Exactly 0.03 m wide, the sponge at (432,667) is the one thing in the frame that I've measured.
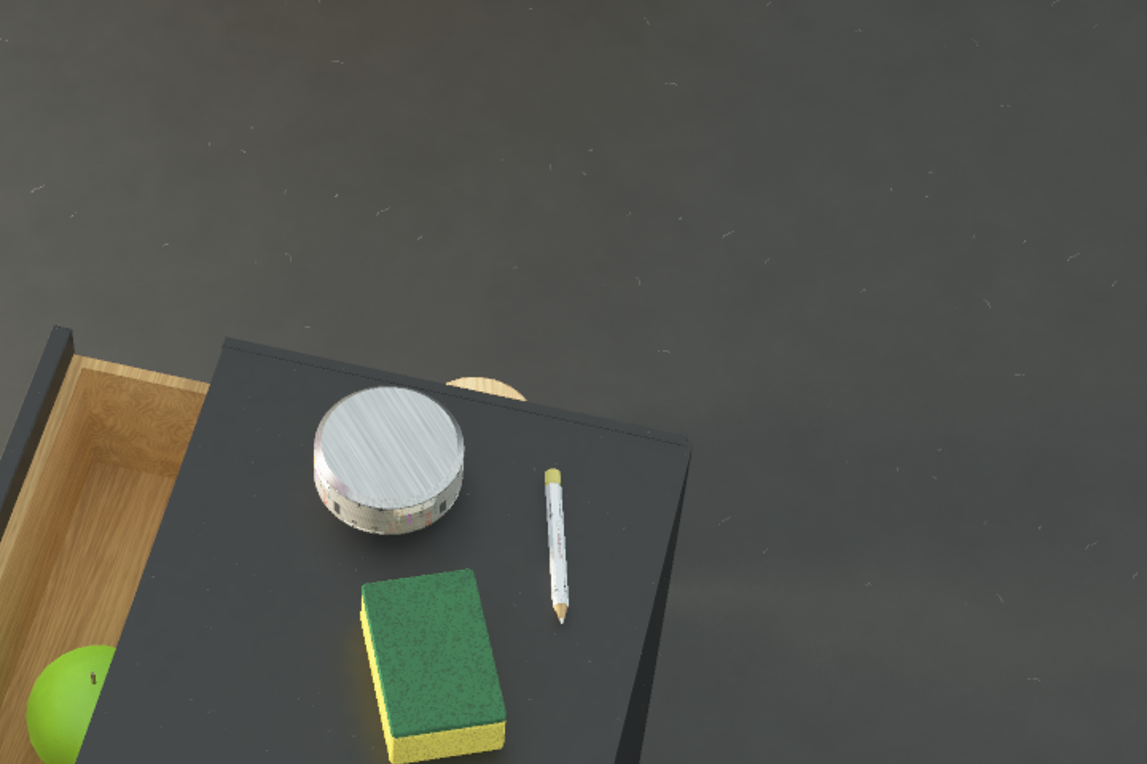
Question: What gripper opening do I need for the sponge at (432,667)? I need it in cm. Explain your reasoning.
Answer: Actual size: about 3.0 cm (from the question)
No estimate is needed, so the answer is 3.0 cm.
